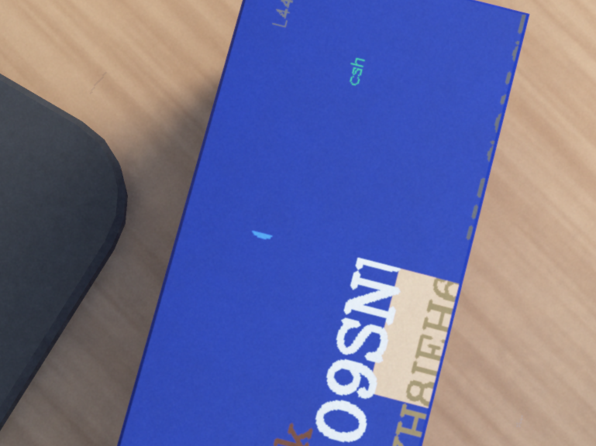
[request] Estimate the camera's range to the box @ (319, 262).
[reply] 457 millimeters from the camera.
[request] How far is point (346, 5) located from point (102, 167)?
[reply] That's roughly 99 millimeters.
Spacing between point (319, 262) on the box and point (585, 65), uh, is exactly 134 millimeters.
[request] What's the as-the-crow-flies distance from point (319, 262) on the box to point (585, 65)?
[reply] You said it's 134 millimeters.
